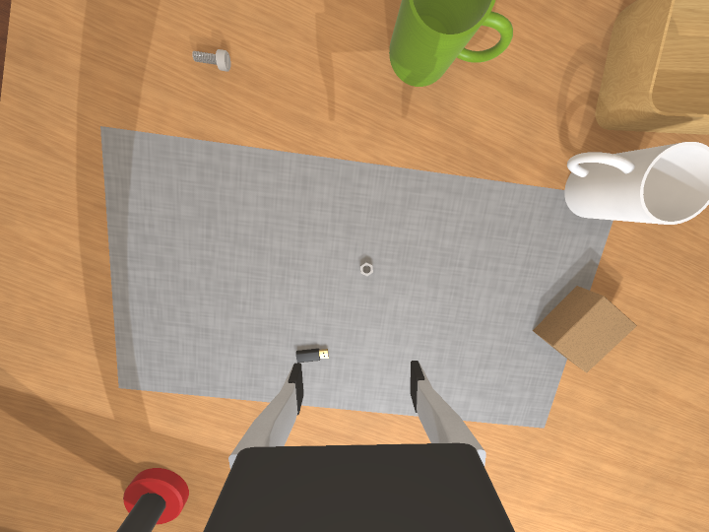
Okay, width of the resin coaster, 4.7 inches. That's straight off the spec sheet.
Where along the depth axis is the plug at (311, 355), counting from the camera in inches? Roughly 15.6 inches.
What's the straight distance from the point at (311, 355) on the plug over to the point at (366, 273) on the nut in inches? I get 5.5 inches.
